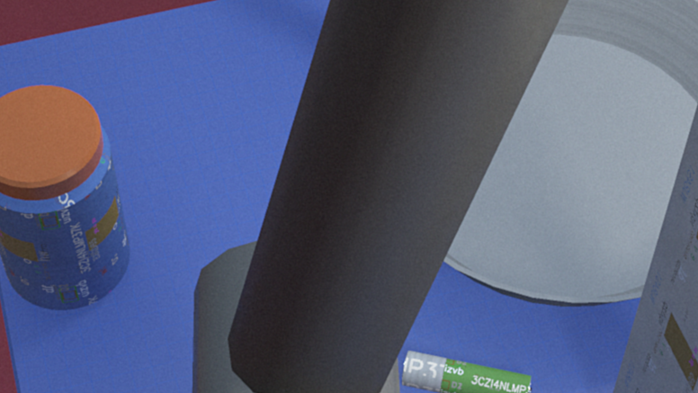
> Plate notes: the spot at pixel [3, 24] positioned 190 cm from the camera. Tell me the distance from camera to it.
190 cm
